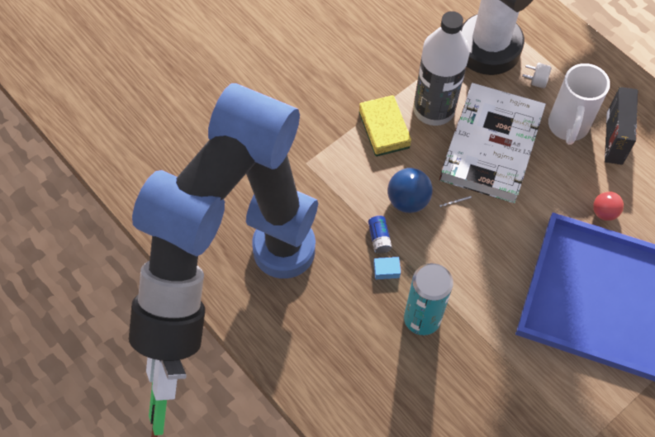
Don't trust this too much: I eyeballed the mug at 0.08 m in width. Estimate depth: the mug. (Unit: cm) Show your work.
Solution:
Real size ≈ 6.3 cm
Endpoints: (558, 94), (597, 112)
Size in the image = √((597 − 558)² + (112 − 94)²) = 43 px
Focal length ≈ 960 px
Distance from the camera = focal length × real size ÷ size in the image = 960 × 6.3 ÷ 43 = 140.7 cm
